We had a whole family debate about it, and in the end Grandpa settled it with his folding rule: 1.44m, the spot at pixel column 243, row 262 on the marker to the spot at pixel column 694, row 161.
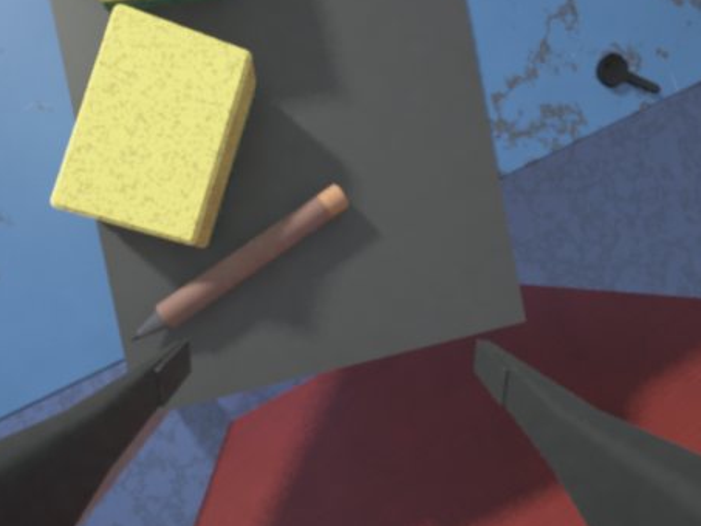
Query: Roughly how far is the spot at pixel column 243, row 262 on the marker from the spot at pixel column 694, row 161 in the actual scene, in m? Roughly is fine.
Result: 1.44m
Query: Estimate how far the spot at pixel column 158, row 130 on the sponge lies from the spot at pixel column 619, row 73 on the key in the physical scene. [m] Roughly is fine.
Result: It comes to 0.24m.
